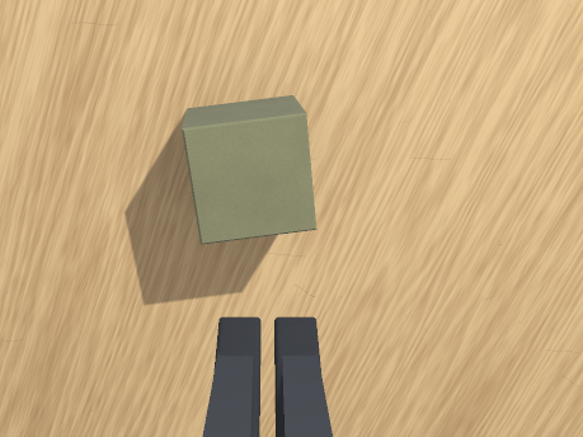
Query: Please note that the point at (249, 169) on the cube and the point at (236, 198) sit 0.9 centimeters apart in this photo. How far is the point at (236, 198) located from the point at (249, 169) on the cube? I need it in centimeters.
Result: 0.9 centimeters.
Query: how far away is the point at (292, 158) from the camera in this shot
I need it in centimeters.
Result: 17.4 centimeters.
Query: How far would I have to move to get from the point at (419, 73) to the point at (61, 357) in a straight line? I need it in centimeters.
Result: 15.7 centimeters.
